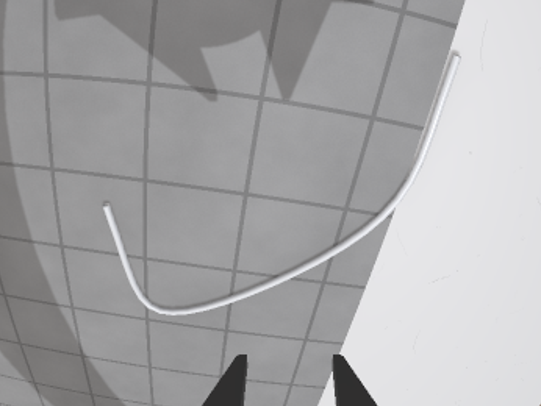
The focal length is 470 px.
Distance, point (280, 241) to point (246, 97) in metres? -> Close to 0.089 m.
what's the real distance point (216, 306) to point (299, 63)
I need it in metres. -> I get 0.164 m.
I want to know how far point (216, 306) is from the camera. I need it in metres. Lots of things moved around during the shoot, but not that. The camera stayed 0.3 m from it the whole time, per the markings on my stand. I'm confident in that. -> The depth is 0.3 m.
